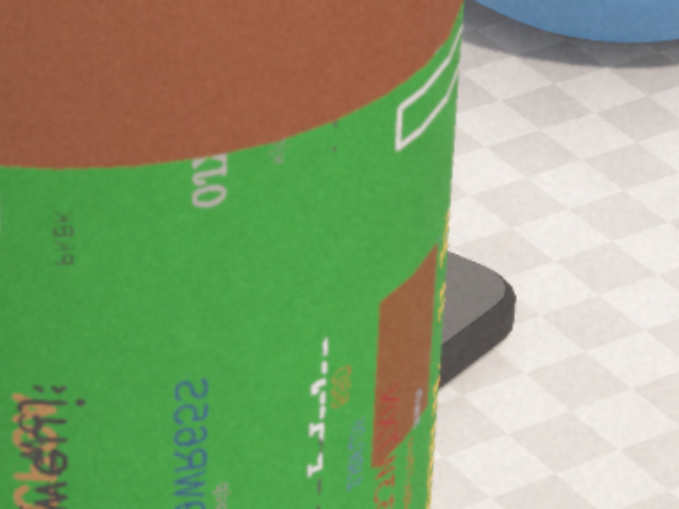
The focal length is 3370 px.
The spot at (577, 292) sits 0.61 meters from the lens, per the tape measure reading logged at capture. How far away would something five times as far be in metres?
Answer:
3.05 meters
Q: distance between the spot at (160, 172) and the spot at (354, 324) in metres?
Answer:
0.04 meters
